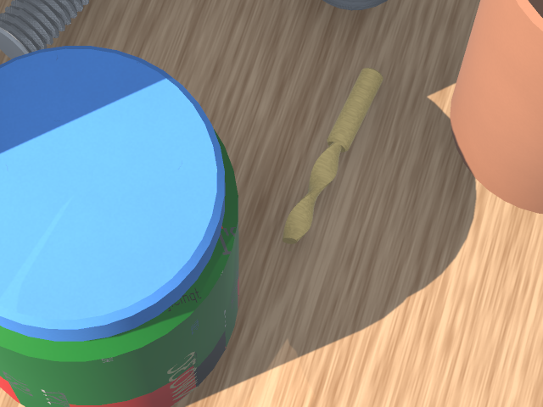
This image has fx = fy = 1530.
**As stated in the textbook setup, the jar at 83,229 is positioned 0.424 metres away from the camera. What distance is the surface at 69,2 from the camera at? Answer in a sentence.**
The scene depth at the surface at 69,2 is 0.547 metres.

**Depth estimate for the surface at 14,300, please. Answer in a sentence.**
The camera sees the surface at 14,300 at a depth of 0.416 metres.

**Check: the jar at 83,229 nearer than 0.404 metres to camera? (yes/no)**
No.

